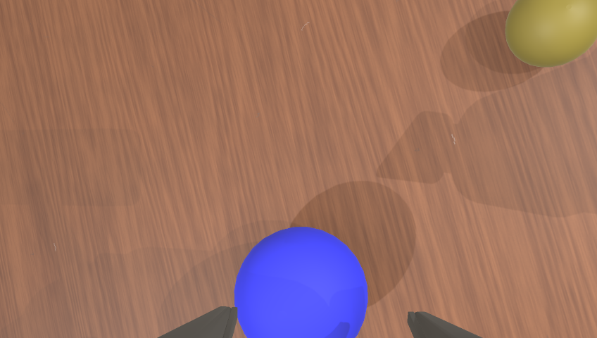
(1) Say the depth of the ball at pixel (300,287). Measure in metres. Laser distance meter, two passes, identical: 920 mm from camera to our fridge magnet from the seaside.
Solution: 0.175m.
